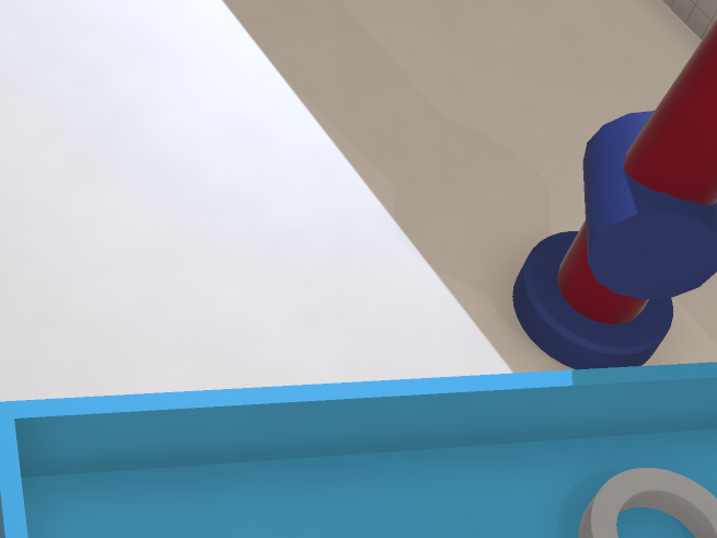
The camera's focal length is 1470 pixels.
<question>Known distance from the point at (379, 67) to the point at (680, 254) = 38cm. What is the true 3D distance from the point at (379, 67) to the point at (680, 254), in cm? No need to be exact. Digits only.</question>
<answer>38</answer>
